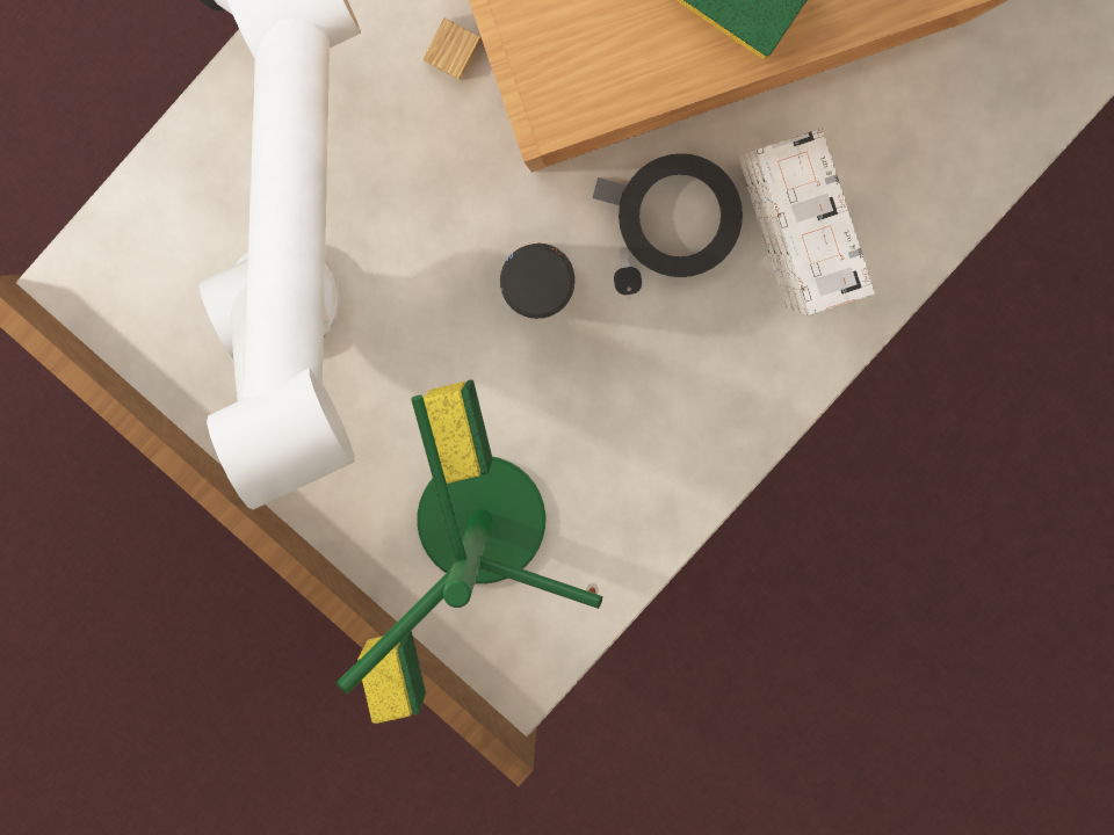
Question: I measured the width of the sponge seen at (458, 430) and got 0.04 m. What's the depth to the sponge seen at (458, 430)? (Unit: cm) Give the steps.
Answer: Physical size ~ 4.0 cm (given)
Edge pixels: (434, 437), (483, 425)
Apparent size = sqrt((483 - 434)**2 + (437 - 425)**2) = 50 px
Focal length ~ 2360 px
Depth = focal length * physical size / apparent size = 2360 * 4.0 / 50 = 188.8 cm
